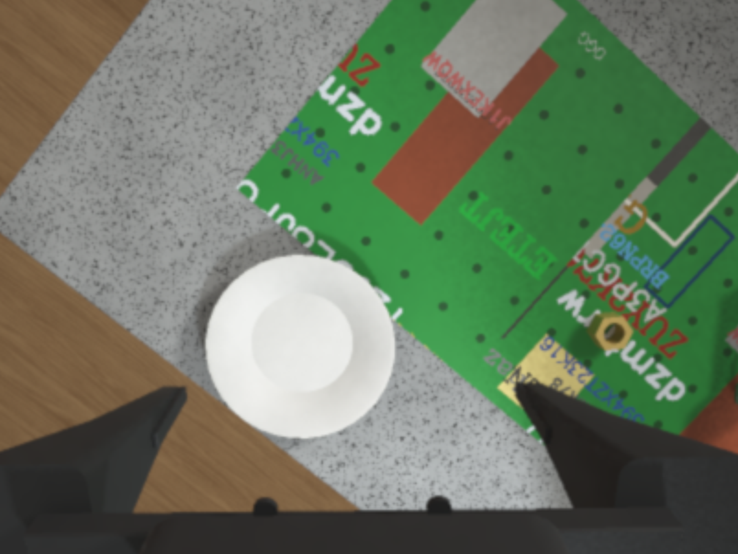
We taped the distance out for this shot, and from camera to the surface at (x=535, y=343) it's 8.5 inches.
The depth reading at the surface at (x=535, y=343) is 8.5 inches.
